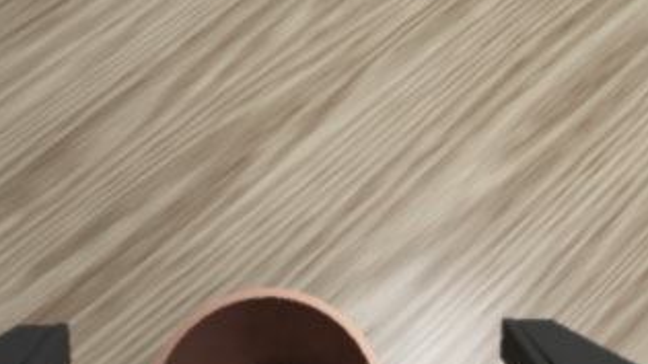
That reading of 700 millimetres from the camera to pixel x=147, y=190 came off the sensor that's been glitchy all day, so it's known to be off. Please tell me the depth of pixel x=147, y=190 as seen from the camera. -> About 374 millimetres.
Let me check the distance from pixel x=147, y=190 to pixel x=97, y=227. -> About 32 millimetres.
